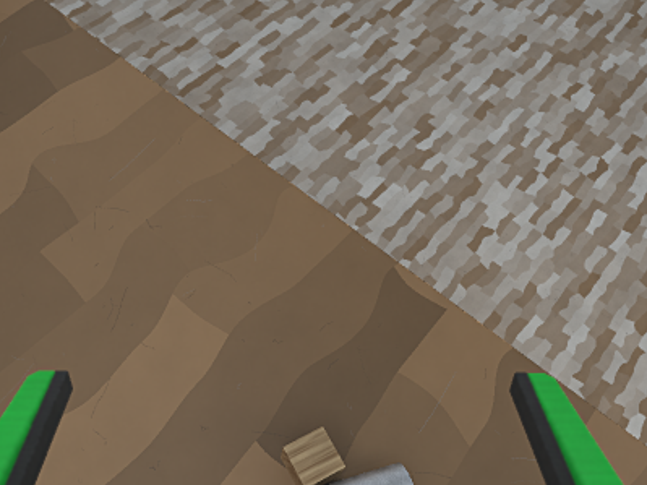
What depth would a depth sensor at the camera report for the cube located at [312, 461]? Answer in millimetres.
382
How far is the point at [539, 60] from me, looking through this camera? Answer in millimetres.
1613
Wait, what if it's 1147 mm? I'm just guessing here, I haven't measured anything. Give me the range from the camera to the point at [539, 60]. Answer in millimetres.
1613
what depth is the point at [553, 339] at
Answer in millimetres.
1207
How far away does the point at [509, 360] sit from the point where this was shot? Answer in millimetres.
467
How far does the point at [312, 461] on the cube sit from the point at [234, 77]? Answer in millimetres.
1225
